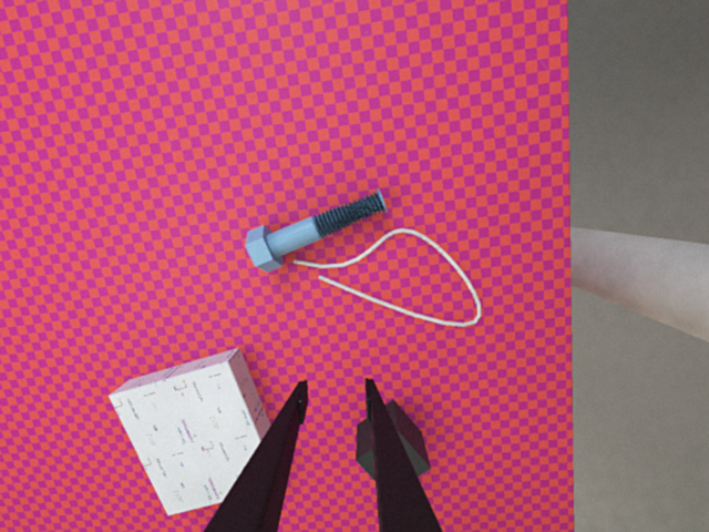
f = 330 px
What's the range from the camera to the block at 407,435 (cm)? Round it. ~28 centimeters.
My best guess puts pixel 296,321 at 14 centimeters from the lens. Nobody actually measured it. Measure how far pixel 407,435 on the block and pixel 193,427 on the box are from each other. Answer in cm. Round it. ~18 centimeters.
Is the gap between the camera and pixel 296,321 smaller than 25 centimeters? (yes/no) No.
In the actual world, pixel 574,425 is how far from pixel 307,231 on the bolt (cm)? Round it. ~127 centimeters.
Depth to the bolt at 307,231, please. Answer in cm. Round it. ~25 centimeters.
